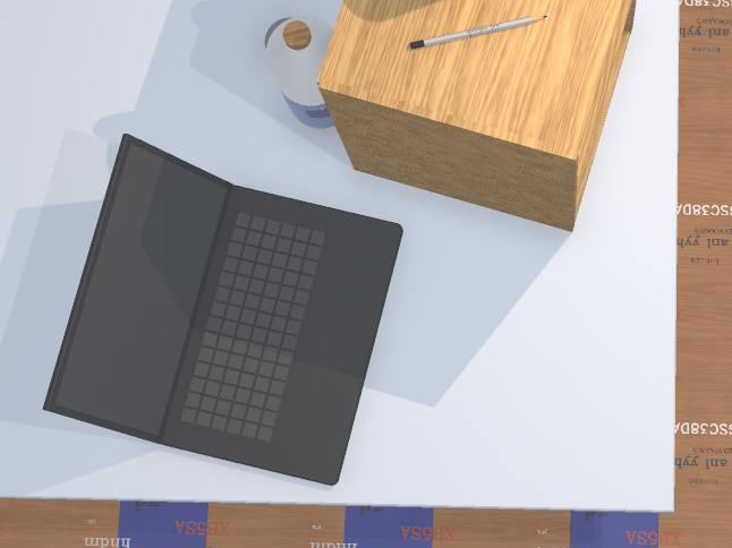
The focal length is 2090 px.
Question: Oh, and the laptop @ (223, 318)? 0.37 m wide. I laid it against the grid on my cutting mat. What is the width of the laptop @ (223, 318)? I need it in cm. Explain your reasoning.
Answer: Real span = 37.0 cm (as stated)
Answer: 37.0 cm
